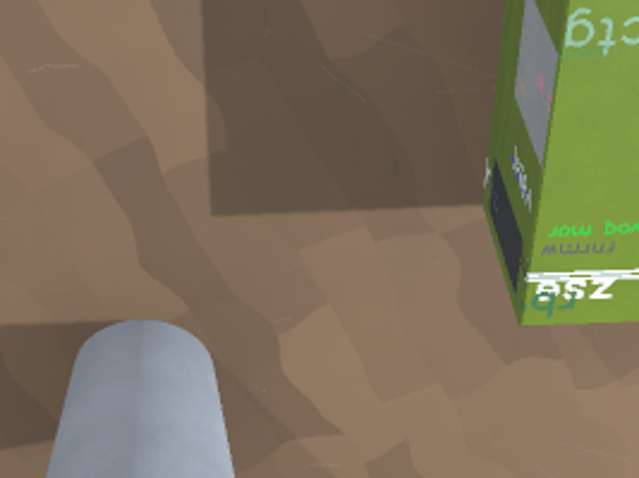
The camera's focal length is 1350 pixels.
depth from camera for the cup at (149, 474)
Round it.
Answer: 17 in
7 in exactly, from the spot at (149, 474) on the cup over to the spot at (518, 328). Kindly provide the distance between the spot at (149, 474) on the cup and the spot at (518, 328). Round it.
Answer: 7 in
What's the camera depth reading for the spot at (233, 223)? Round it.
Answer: 21 in
